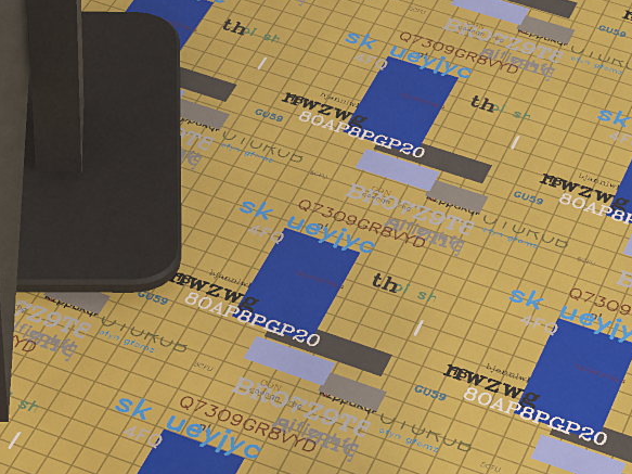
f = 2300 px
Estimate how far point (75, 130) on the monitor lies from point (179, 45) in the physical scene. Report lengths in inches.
5 in.
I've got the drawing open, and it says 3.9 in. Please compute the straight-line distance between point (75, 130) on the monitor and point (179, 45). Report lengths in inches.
3.9 in.
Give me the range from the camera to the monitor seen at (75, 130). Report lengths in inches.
38 in.
